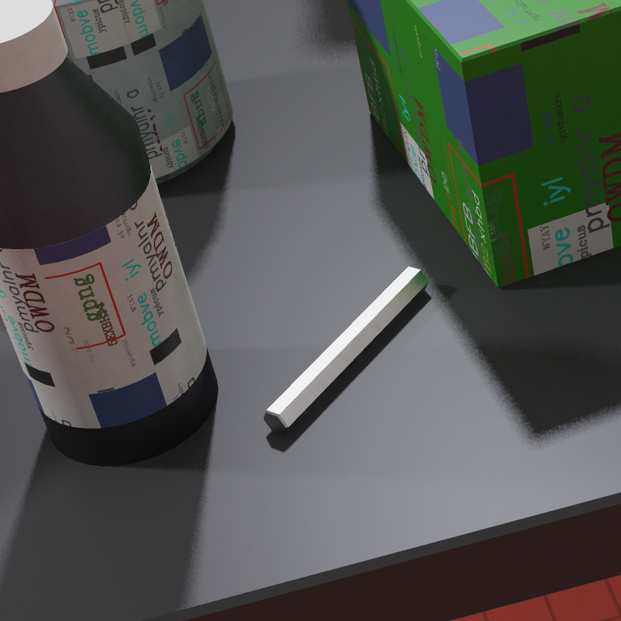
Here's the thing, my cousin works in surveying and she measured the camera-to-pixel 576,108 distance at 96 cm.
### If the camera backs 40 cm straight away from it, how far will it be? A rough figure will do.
136 cm.

